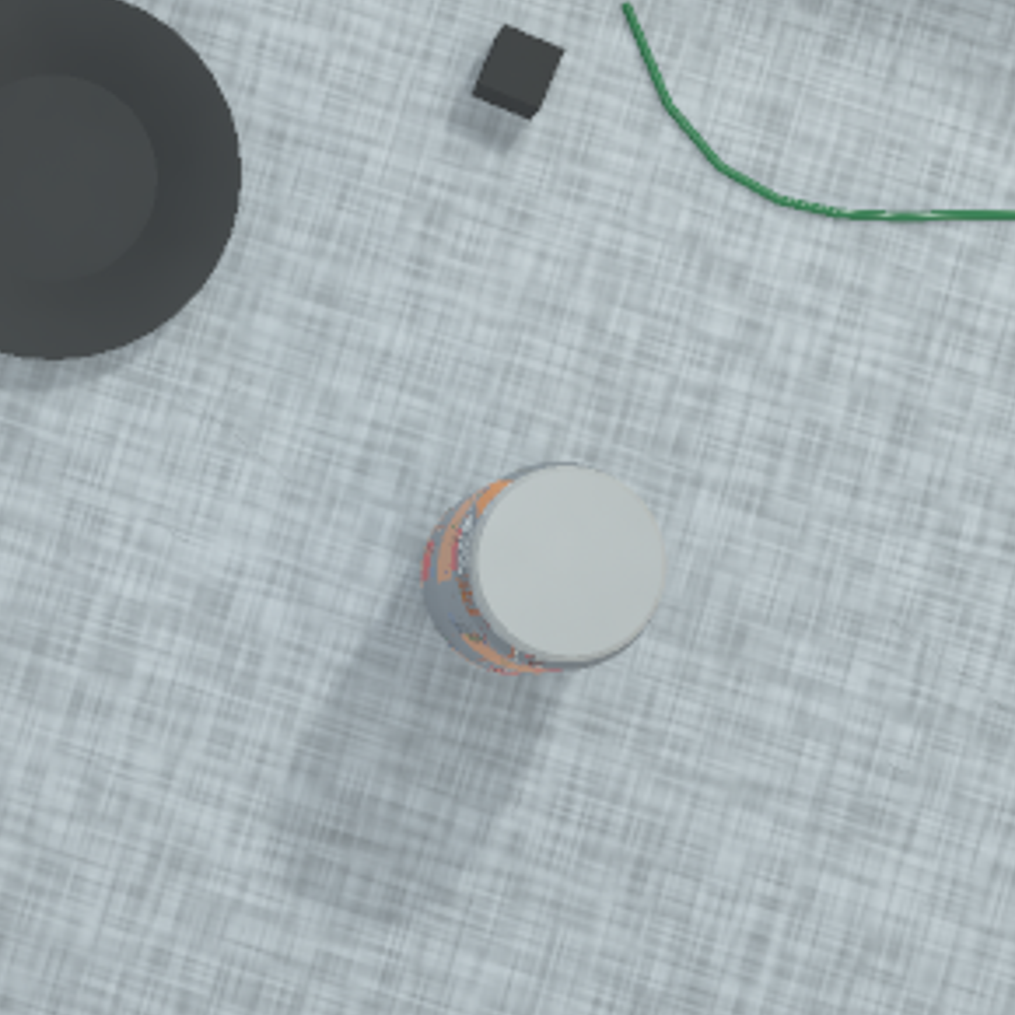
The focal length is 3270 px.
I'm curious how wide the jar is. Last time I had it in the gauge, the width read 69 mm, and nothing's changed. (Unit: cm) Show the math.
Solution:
Actual span = 6.9 cm (your figure)
No estimate is needed, so the answer is 6.9 cm.
